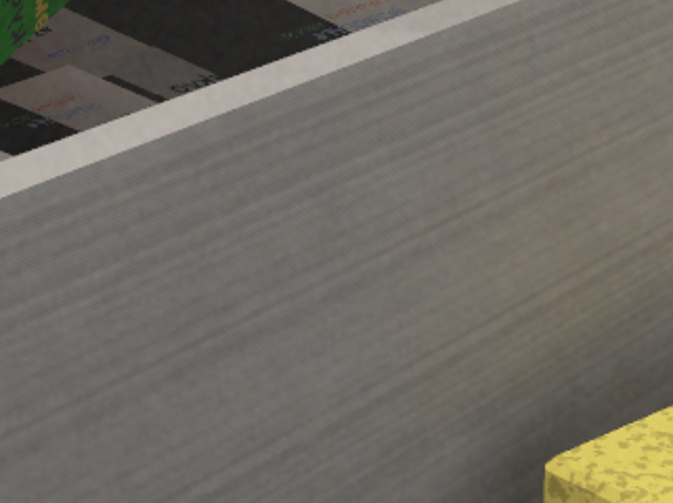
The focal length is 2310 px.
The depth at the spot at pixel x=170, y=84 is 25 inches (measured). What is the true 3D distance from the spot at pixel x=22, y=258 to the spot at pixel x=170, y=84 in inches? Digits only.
10.9
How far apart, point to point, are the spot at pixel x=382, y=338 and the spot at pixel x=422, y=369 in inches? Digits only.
0.7
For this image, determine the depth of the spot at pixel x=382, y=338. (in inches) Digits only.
17.5
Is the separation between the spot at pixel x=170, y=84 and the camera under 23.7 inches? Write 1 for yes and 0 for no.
0
